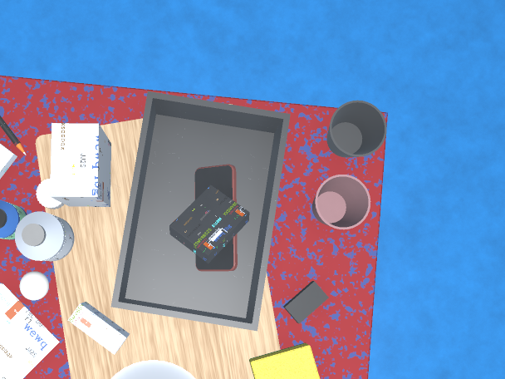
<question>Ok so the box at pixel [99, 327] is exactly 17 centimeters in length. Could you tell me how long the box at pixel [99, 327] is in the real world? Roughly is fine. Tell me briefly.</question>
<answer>It's 17 centimeters long.</answer>
